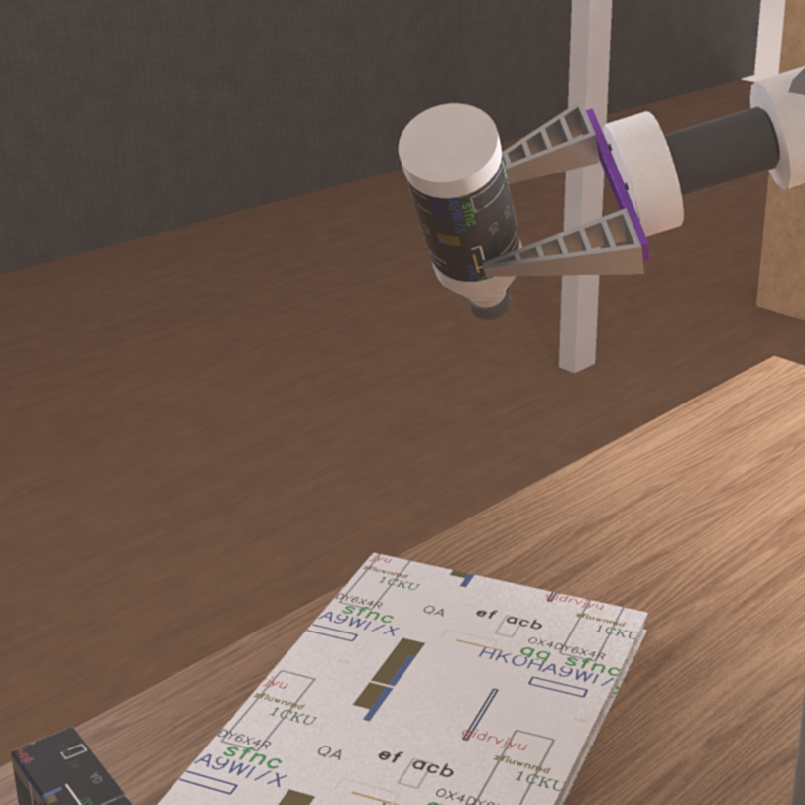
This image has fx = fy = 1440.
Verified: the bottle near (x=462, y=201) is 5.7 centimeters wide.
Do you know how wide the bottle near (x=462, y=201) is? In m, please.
0.057 meters.
